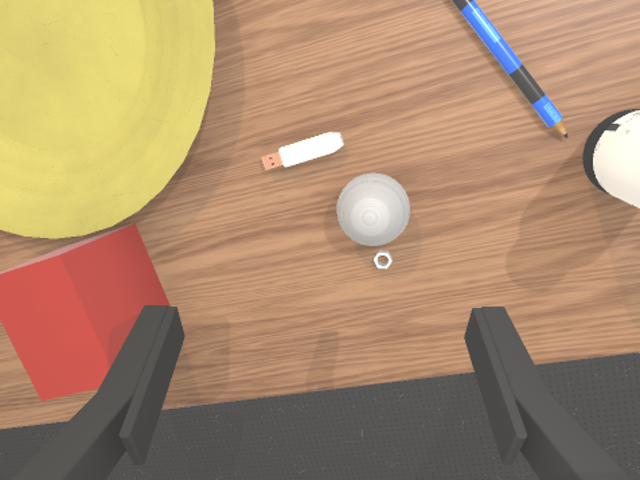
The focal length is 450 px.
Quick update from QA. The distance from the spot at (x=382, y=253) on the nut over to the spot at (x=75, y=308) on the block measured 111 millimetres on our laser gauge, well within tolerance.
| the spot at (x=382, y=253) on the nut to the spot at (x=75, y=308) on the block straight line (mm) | 111 |
